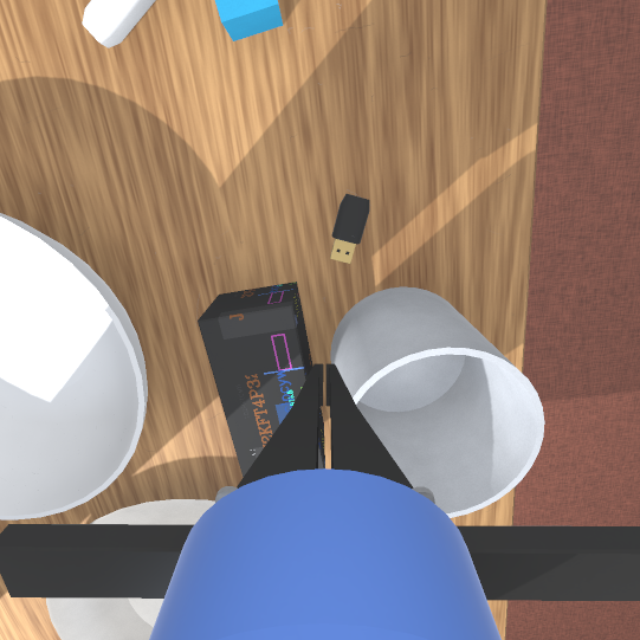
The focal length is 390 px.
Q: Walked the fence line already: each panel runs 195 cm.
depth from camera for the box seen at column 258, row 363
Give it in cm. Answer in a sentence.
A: The z-distance from the camera to the box seen at column 258, row 363 is 20 cm.
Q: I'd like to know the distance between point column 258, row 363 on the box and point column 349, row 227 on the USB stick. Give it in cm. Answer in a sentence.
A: Between point column 258, row 363 on the box and point column 349, row 227 on the USB stick, the distance is 8.8 cm.
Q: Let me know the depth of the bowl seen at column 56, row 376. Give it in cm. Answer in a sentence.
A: The scene depth at the bowl seen at column 56, row 376 is 25 cm.
